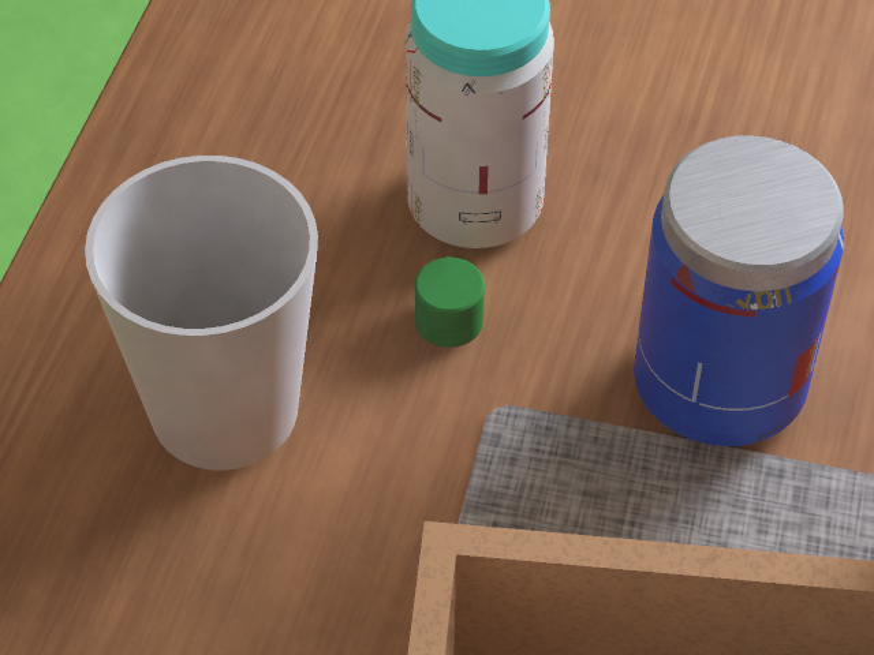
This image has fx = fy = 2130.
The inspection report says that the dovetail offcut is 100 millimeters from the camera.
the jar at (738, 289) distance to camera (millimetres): 785
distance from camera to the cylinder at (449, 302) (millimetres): 879
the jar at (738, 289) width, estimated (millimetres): 70
